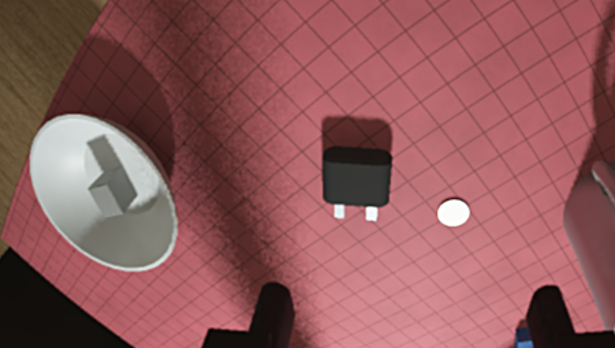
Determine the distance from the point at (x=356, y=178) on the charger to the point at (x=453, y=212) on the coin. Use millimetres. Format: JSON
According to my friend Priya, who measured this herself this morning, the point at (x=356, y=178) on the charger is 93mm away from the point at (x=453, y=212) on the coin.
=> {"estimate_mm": 93}
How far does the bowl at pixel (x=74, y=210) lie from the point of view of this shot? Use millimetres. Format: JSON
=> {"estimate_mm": 394}
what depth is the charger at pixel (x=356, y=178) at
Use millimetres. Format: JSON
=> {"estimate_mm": 314}
